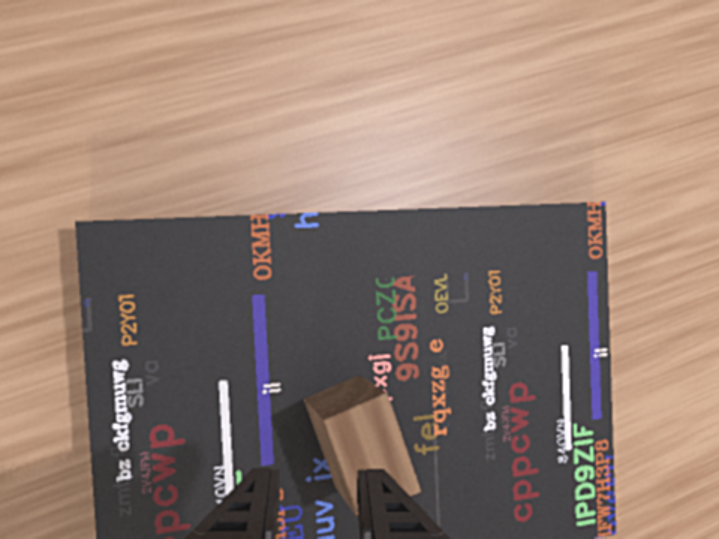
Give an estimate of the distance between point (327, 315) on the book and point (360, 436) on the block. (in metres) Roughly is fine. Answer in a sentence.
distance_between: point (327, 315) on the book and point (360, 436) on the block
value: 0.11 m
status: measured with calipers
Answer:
Measured point to point, point (327, 315) on the book and point (360, 436) on the block are 0.11 m apart.
